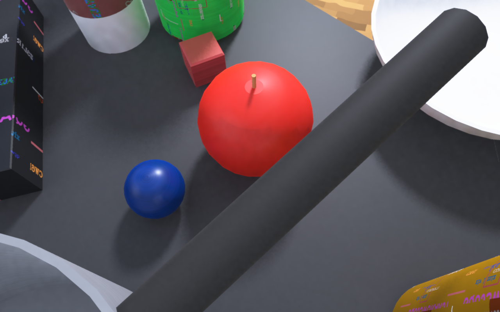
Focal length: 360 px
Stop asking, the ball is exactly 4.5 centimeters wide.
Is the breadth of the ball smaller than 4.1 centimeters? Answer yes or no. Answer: No.
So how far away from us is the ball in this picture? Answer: About 26.4 centimeters.
